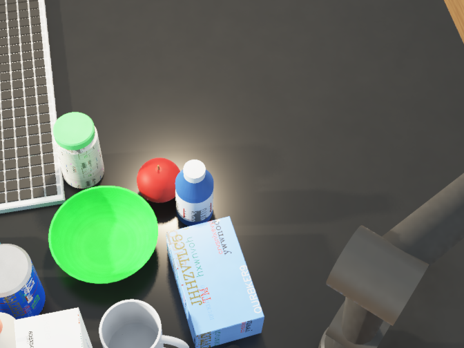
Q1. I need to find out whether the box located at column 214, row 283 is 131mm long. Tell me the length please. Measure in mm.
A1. 163mm

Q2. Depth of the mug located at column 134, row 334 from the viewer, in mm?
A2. 1028mm

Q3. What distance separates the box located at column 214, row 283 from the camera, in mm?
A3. 1008mm

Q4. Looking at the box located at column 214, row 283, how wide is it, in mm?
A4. 96mm

